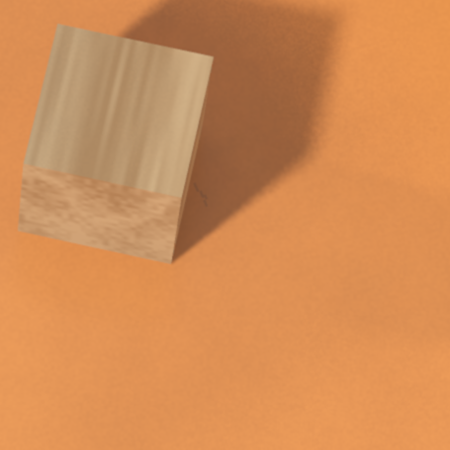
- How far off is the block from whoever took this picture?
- 73.1 centimetres
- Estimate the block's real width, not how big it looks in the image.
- 2.6 centimetres
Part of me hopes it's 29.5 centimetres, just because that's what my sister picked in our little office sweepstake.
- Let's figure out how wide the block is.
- 2.6 centimetres
